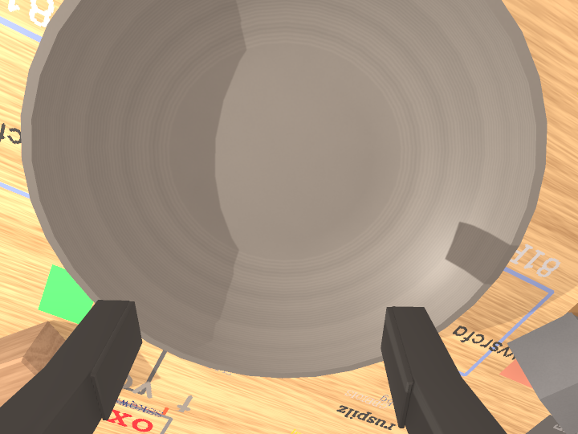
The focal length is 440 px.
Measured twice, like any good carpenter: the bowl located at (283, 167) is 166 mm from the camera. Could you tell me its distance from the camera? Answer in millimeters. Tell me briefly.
The range from the camera to the bowl located at (283, 167) is 166 mm.

